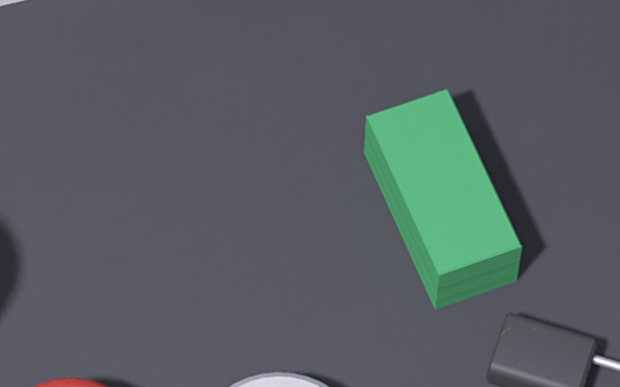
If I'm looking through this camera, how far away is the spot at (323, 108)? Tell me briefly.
1.74 m, roughly.
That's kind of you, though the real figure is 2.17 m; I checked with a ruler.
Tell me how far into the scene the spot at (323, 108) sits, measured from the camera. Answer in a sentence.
The camera is 2.17 m from the spot at (323, 108).
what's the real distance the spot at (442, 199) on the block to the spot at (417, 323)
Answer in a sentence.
I get 0.08 m.
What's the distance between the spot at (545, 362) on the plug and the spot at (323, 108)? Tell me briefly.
Straight line: 0.24 m.
